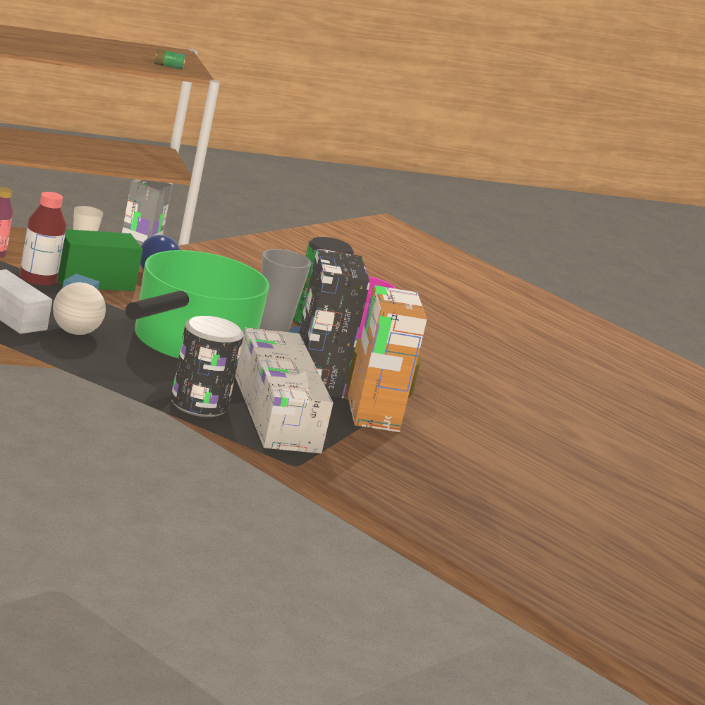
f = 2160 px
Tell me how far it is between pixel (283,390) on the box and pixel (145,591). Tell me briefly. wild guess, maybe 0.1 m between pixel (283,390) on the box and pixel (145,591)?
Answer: Just about 1.35 m.
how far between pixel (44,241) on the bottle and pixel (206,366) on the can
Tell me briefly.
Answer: Somewhere around 0.42 m.
